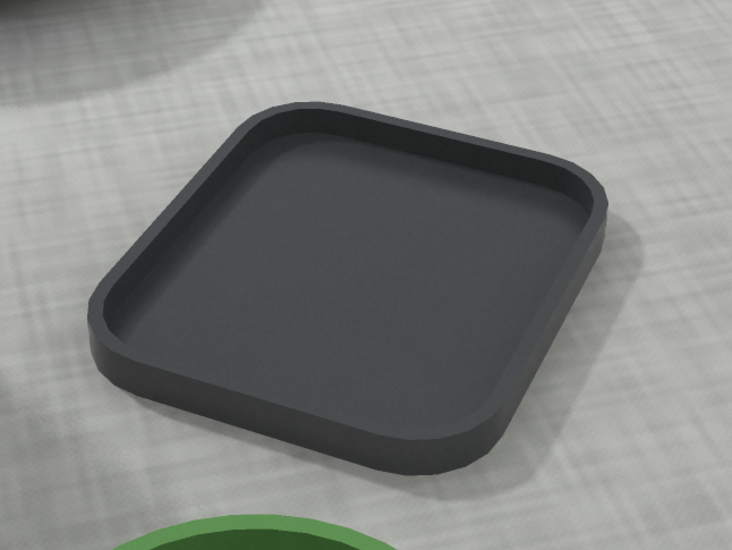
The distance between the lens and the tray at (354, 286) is 0.456 meters.
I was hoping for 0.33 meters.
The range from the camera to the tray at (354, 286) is 0.456 meters.
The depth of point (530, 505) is 0.399 meters.
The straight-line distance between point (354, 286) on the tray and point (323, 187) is 0.045 meters.
